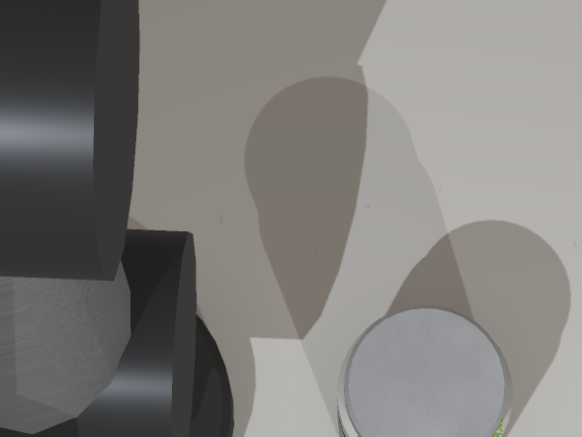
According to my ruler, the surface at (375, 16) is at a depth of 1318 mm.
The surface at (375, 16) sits 1318 mm from the camera.
